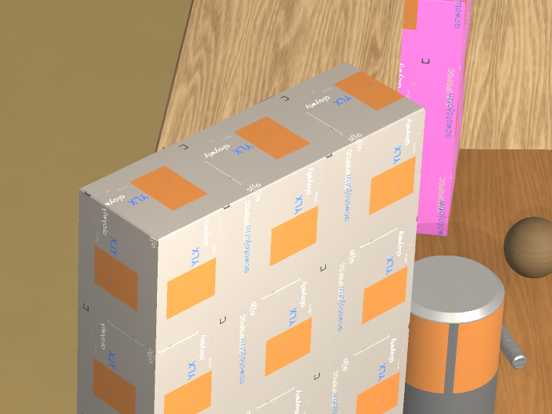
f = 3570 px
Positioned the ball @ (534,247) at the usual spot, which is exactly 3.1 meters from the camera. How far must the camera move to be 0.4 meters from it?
That comes to 2.7 meters.

